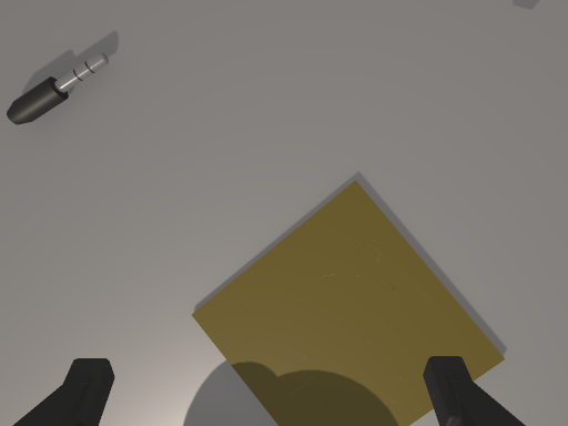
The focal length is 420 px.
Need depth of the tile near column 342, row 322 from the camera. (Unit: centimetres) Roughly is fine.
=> 20 cm
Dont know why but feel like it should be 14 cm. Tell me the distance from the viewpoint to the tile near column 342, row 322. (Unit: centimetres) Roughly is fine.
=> 20 cm
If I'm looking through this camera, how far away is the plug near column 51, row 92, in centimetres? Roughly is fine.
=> 21 cm
